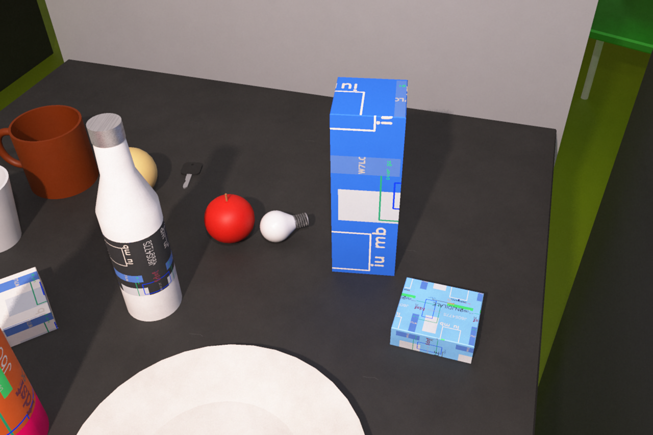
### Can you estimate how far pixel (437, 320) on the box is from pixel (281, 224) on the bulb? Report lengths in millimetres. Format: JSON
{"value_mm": 219}

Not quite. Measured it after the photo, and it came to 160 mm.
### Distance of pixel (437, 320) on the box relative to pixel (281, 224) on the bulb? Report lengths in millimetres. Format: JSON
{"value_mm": 160}

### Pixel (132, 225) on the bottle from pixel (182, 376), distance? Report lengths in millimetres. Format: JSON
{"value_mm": 112}

